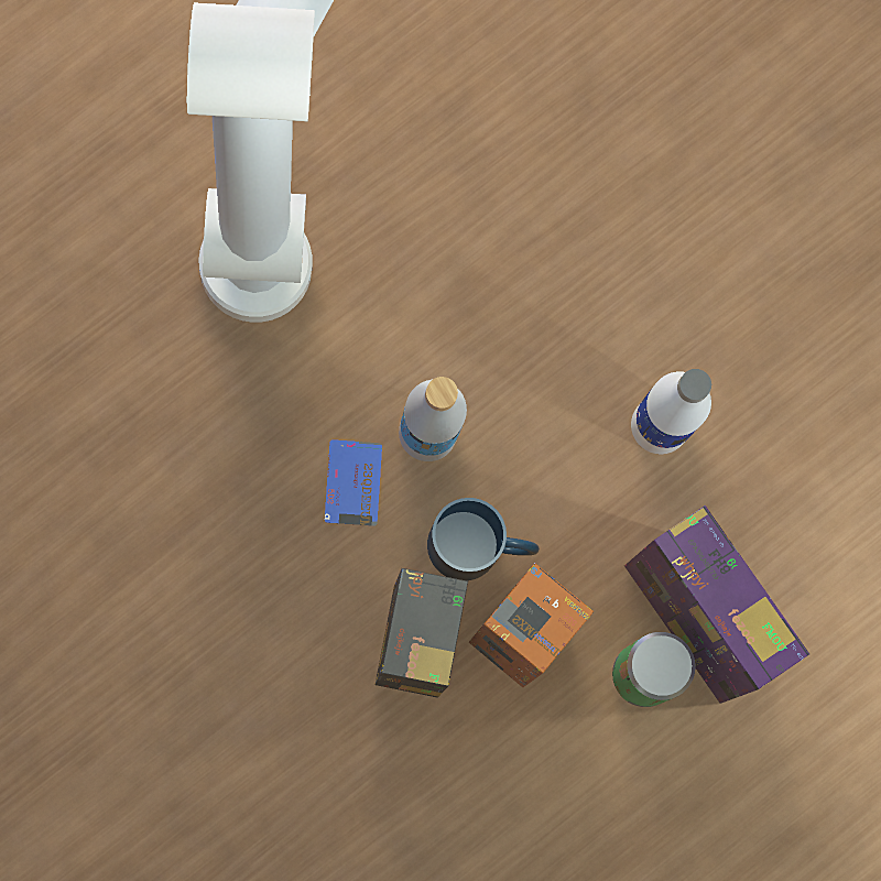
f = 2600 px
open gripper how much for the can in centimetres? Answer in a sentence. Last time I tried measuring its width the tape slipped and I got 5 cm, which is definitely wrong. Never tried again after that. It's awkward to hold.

That'd be about 6 cm.

